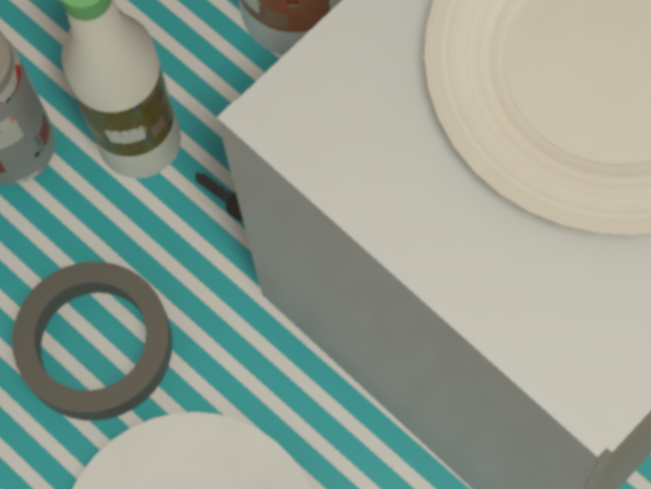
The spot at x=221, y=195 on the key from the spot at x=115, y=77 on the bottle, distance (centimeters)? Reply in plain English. Roughly 16 cm.
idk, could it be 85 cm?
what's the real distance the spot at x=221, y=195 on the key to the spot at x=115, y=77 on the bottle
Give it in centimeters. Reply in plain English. 16 cm
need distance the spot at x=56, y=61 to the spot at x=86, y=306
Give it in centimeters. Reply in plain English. That's roughly 19.1 cm.
